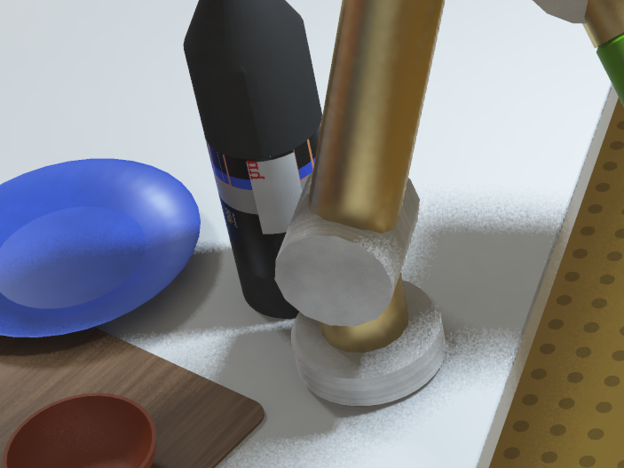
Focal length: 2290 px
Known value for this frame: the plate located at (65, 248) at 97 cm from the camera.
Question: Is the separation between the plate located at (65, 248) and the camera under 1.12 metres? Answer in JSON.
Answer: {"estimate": true}

